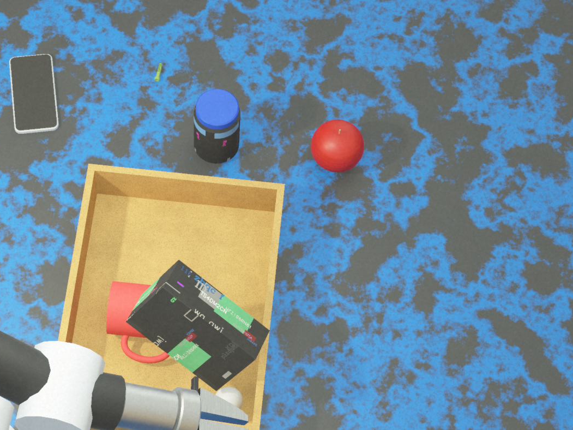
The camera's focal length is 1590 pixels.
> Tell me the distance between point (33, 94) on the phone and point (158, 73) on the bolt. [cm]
20 cm
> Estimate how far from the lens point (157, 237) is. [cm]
245 cm
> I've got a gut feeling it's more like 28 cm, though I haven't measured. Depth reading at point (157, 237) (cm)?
245 cm
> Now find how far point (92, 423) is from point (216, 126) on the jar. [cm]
67 cm
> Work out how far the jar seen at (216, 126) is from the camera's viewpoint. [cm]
242 cm
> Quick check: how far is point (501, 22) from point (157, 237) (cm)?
70 cm
